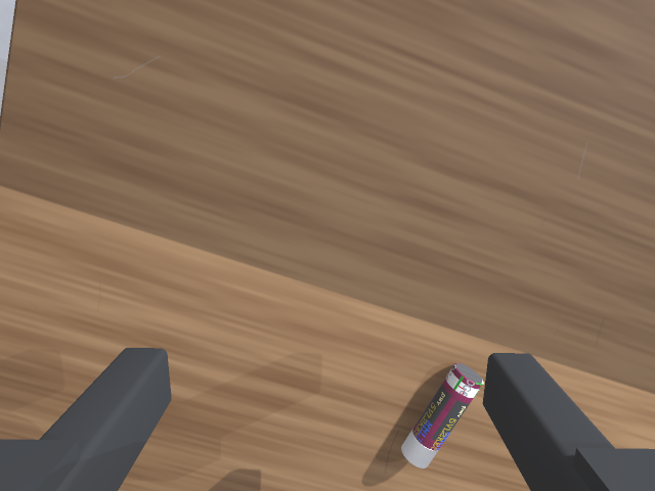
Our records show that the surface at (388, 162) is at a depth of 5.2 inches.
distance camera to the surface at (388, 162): 5.2 inches
